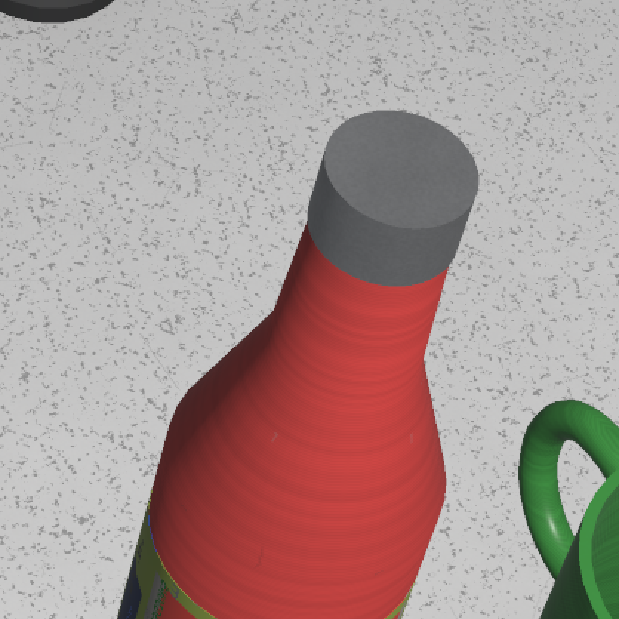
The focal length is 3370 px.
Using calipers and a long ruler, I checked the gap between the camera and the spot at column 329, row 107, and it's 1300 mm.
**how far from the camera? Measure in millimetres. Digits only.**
1300

